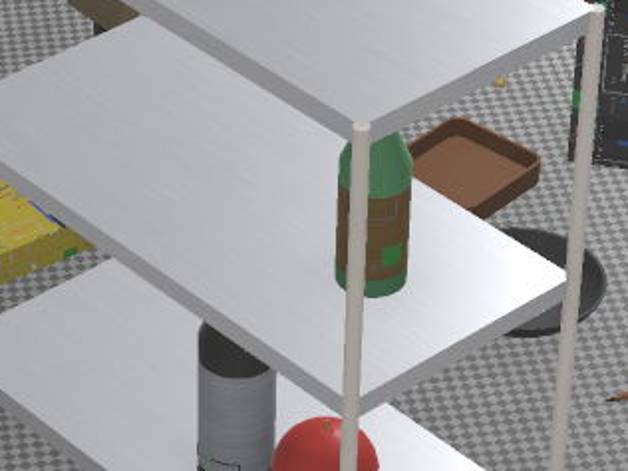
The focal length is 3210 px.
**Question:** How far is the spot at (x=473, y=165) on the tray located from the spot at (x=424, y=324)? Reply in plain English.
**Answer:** roughly 1.9 feet

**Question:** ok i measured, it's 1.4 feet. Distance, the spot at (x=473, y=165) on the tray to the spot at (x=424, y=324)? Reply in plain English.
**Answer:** I get 1.4 feet.

